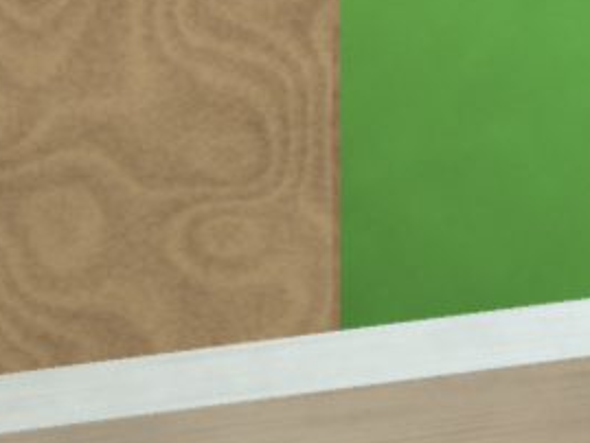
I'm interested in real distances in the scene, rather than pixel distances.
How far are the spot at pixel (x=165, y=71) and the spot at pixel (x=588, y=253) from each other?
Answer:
47.6 cm
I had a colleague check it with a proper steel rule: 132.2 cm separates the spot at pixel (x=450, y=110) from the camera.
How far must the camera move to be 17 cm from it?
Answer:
115.2 cm
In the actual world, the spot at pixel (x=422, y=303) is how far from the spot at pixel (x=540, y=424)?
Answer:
67.5 cm
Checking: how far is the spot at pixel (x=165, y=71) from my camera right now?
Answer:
94 cm
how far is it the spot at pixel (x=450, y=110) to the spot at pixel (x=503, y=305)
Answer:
12 cm
